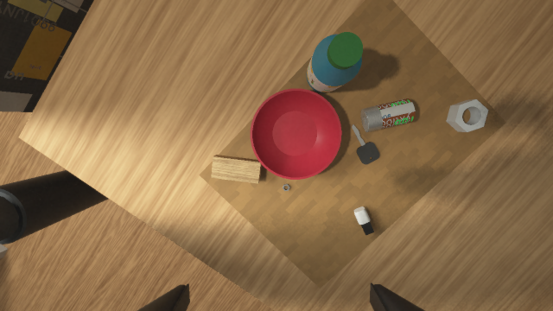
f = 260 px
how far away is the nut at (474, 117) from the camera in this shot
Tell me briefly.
Around 36.3cm.

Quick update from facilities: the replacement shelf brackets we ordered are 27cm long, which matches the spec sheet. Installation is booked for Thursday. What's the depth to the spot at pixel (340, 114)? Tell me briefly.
Roughly 37.8cm from the viewpoint.

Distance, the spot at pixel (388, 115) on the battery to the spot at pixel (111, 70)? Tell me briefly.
roughly 39.2cm

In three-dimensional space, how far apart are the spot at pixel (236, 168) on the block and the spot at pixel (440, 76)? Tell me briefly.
About 31.1cm, straight-line.

